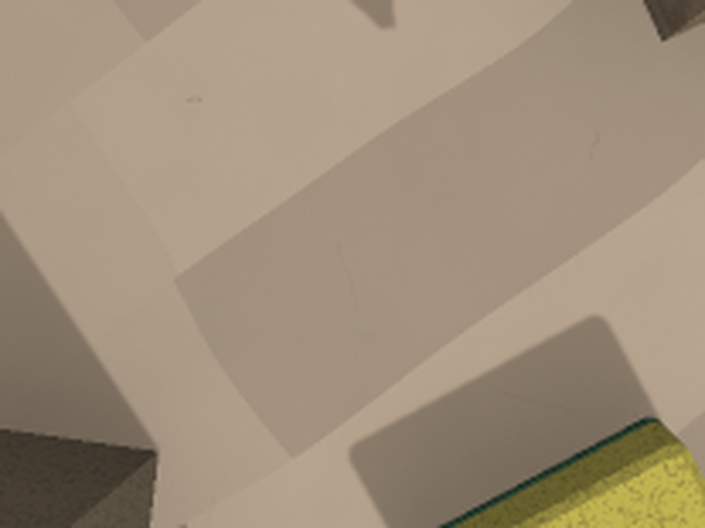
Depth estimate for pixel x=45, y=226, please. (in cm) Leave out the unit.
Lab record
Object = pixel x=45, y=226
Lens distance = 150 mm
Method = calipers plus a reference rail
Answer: 15
